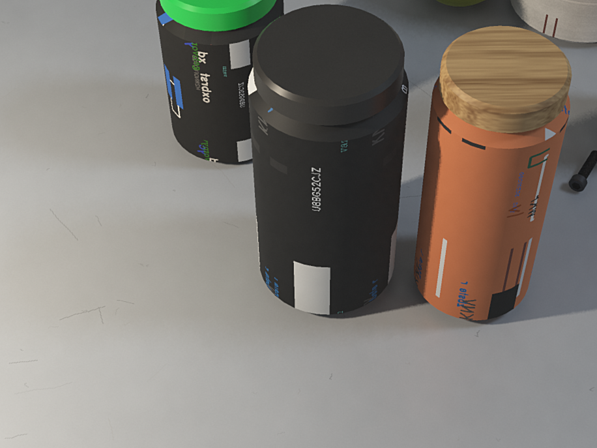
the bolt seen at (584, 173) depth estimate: 63.4 cm
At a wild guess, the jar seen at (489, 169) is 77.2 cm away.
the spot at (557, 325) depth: 57.6 cm
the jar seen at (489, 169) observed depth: 48.7 cm
